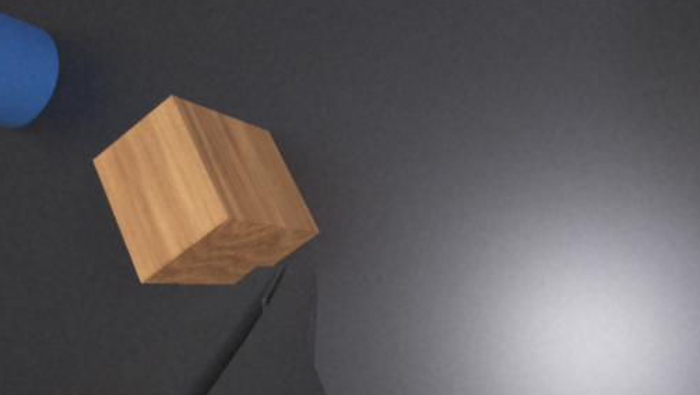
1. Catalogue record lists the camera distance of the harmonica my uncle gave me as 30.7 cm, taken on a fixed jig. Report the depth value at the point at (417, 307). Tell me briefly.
Roughly 23 cm from the viewpoint.
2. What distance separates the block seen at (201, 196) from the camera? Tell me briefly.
Approximately 21.2 cm.
